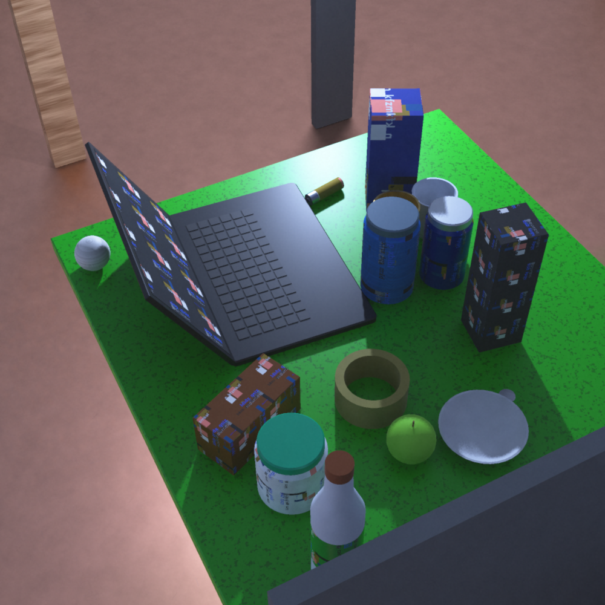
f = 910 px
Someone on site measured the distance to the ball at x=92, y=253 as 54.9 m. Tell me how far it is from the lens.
That 54.9 m doesn't fit this picture. I'd estimate 54.9 in.
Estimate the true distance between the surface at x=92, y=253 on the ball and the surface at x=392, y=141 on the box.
Approx. 19.3 in.
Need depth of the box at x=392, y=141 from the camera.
Approx. 55.1 in.
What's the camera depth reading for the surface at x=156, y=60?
Approx. 126.5 in.
